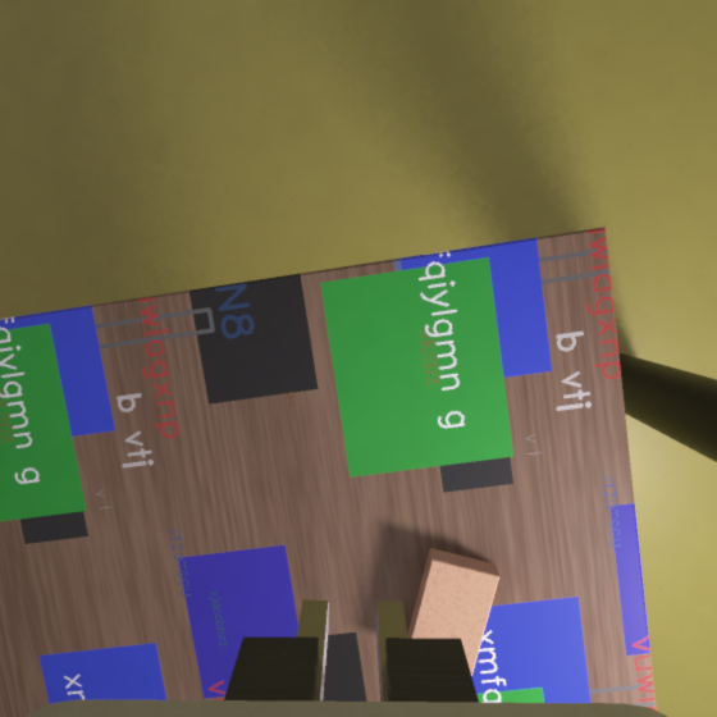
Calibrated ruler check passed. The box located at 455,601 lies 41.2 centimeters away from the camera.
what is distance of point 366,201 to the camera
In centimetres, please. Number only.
91.9
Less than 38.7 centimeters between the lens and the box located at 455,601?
no
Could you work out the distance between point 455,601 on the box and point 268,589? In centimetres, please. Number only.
13.2
